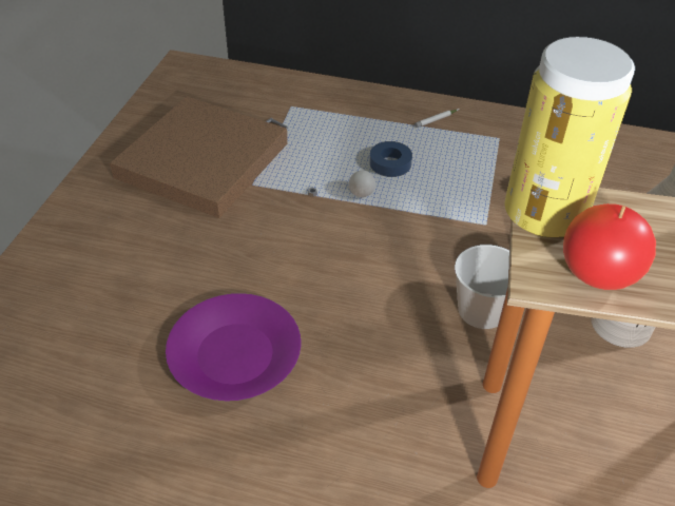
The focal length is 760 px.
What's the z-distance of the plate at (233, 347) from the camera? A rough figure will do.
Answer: 93 centimeters
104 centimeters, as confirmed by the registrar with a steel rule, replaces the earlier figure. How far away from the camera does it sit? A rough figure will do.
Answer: 104 centimeters
